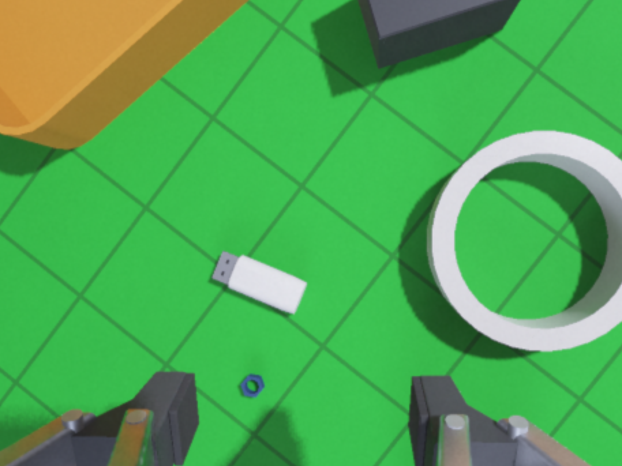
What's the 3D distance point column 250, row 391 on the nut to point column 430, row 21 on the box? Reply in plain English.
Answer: The Euclidean distance from point column 250, row 391 on the nut to point column 430, row 21 on the box measures 188mm.
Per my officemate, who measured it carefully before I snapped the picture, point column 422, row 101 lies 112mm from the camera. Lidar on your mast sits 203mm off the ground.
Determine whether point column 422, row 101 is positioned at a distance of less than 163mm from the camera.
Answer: Yes.
